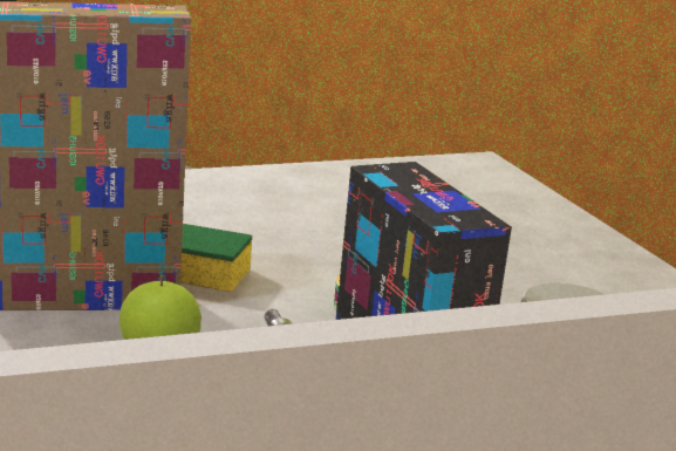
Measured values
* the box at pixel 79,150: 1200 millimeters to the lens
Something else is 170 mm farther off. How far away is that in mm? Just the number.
1370
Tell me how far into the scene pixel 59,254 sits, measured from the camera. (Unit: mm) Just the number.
1233
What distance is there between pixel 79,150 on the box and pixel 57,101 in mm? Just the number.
51
